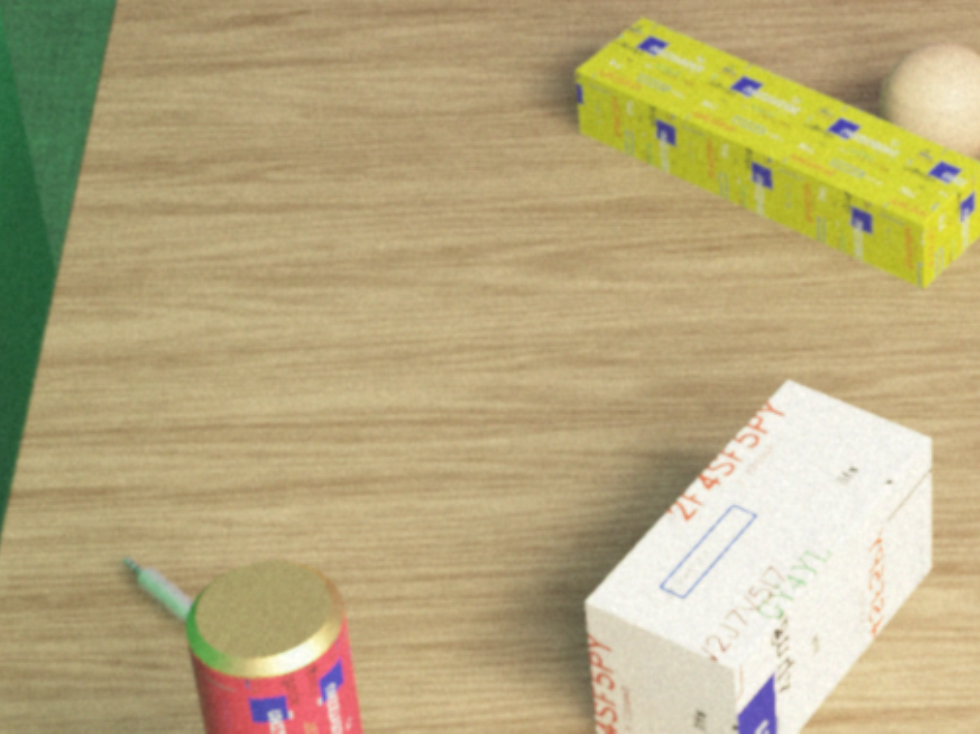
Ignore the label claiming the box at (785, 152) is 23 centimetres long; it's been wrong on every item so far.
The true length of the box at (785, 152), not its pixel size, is 20 centimetres.
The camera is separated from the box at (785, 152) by 146 centimetres.
